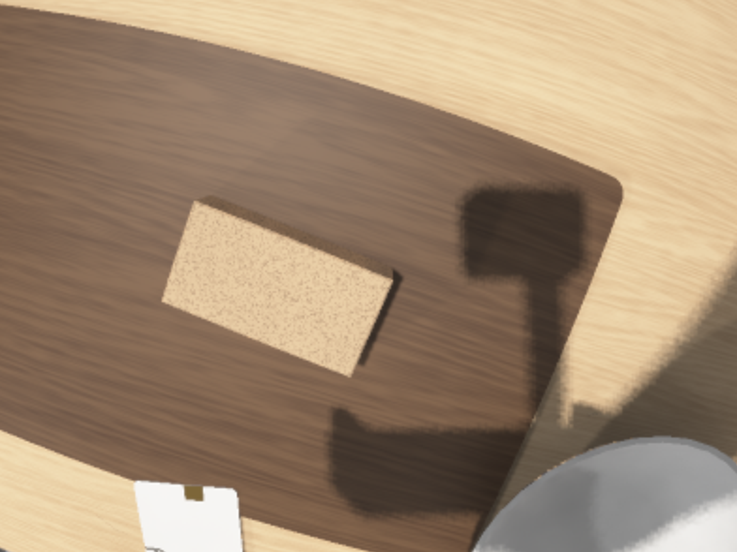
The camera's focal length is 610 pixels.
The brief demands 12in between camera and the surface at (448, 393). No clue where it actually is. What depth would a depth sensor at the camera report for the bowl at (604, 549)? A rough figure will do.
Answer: 11in
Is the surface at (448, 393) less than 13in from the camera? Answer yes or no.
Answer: Yes
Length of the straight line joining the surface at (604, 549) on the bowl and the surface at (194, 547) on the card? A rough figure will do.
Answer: 8in
